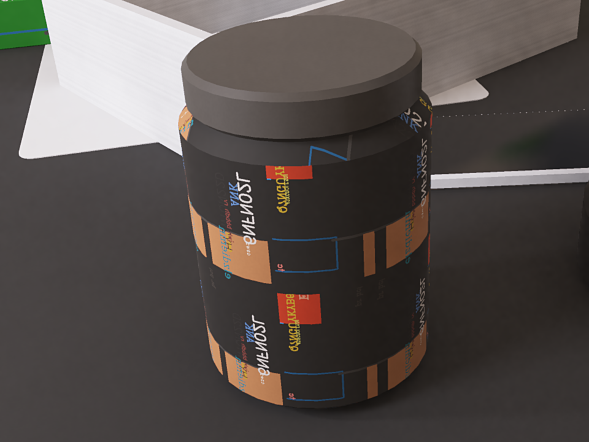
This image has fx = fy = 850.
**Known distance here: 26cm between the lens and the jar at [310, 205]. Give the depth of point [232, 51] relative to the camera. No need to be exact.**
28cm

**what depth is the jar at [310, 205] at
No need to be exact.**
26cm

